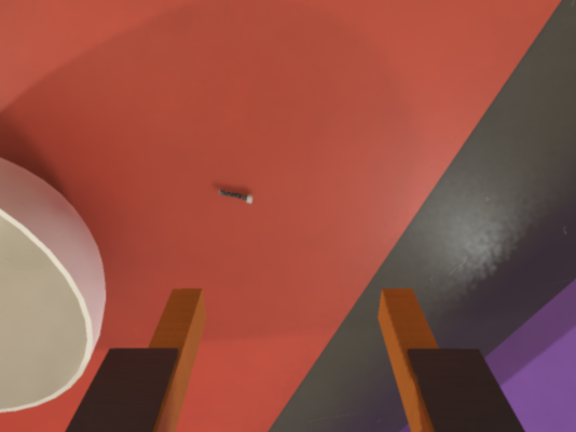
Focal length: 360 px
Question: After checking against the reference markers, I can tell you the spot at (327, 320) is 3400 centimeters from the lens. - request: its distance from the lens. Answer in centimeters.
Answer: About 30 centimeters, going by the photo. Is 3400 centimeters a typo?

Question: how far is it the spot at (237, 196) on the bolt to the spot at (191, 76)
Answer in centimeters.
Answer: ~8 centimeters

